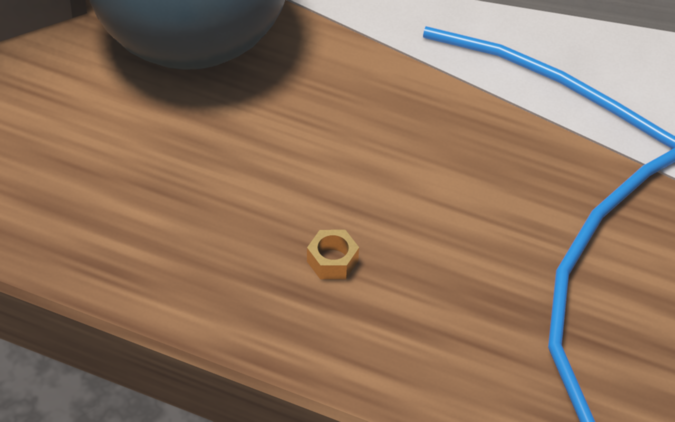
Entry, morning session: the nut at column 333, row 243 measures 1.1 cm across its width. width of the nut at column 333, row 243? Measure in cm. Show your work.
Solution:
Actual size = 1.1 cm (your figure)
There's nothing to calculate: the width is 1.1 cm.
